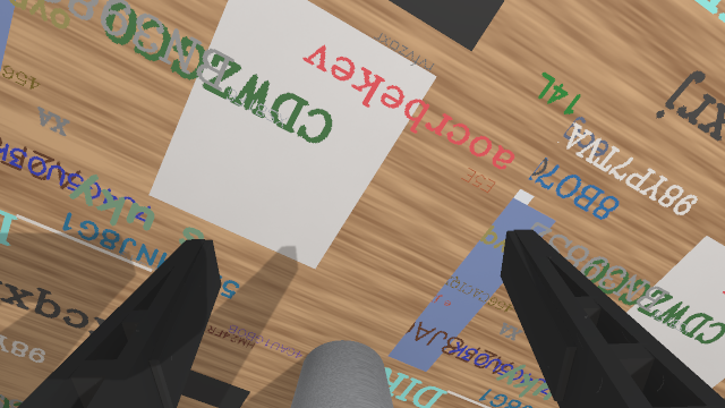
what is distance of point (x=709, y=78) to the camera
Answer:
7.9 inches.
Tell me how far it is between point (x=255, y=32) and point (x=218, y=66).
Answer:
0.8 inches.
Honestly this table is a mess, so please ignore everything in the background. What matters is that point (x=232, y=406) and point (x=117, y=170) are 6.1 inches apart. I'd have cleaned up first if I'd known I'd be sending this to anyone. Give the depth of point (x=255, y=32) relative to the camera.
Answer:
7.6 inches.
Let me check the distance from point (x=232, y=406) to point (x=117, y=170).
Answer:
6.1 inches.
